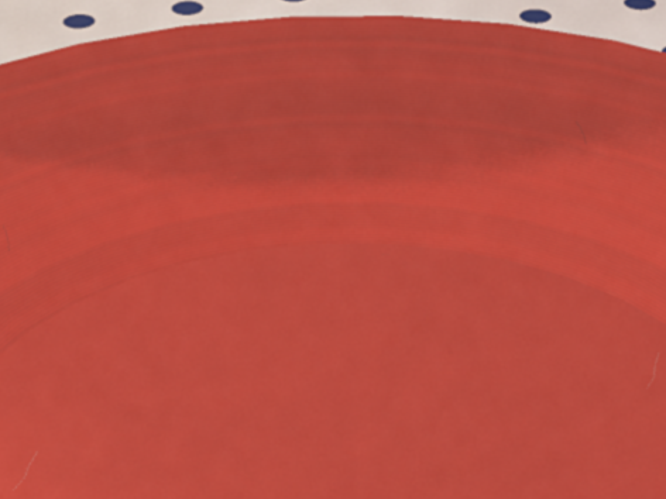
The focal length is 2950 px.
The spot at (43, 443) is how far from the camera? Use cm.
37.3 centimetres
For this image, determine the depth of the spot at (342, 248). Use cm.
41.3 centimetres
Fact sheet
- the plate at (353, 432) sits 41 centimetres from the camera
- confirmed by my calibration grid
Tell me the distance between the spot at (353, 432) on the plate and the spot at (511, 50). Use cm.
9 centimetres
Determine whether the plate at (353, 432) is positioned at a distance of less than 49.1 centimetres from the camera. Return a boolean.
True
